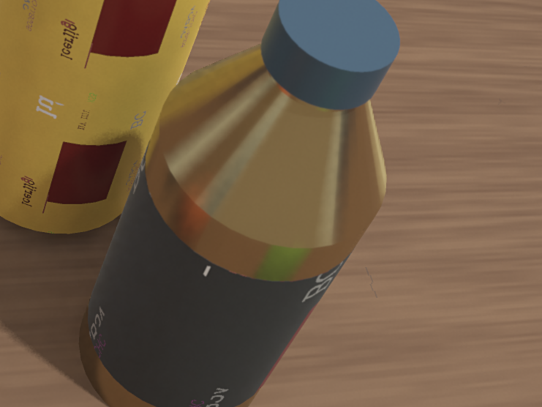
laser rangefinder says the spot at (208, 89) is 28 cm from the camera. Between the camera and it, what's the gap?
The stated value is 28 cm.
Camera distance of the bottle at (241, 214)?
Depth: 27.3 cm.
